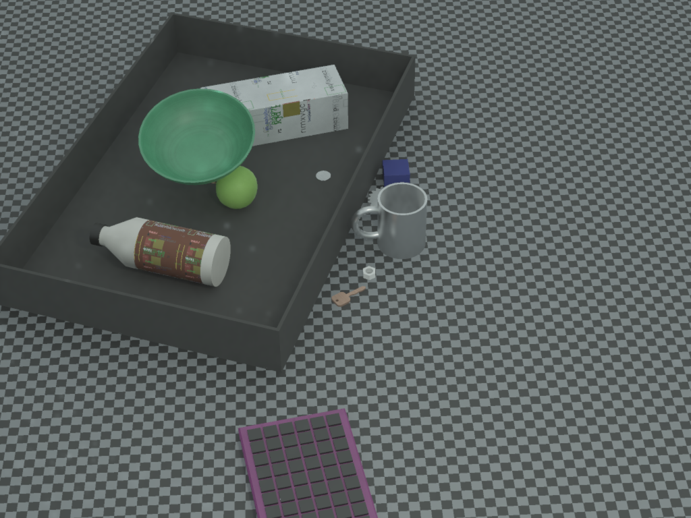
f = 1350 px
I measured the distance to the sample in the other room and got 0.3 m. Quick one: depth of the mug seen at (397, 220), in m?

1.8 m

